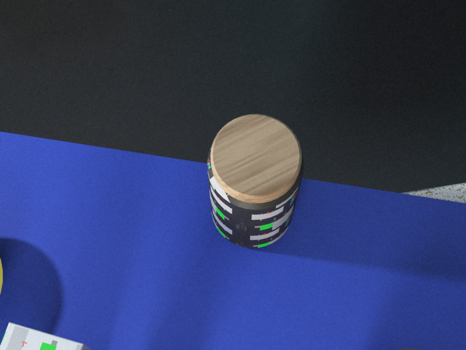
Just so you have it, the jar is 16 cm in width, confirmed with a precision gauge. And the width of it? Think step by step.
Real size ≈ 16.0 cm (from the question)
So the width is 16.0 cm.
